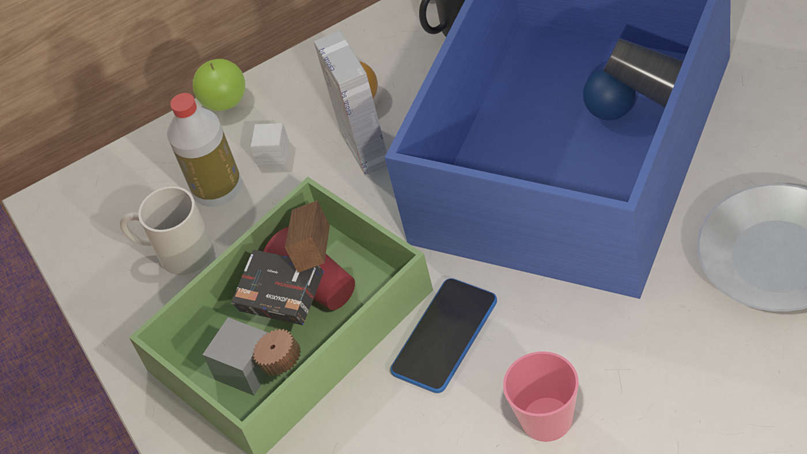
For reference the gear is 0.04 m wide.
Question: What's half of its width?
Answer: 0.02 m

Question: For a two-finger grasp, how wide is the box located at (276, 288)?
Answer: approx. 0.07 m

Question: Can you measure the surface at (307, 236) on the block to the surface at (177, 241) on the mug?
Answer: approx. 0.15 m

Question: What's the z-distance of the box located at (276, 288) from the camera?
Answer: approx. 1.4 m

